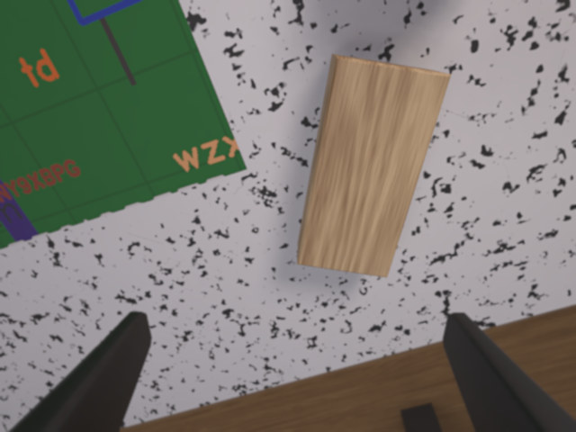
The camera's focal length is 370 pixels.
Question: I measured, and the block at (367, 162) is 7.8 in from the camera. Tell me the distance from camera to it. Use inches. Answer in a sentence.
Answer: The distance between the lens and the block at (367, 162) is 7.8 in.

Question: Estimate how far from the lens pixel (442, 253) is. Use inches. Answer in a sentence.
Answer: The distance between the lens and pixel (442, 253) is 10 in.

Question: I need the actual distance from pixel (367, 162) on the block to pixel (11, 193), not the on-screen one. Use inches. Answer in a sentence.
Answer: The straight-line distance between pixel (367, 162) on the block and pixel (11, 193) is 9.1 in.

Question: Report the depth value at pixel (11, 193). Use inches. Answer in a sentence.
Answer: The distance between the lens and pixel (11, 193) is 9.8 in.

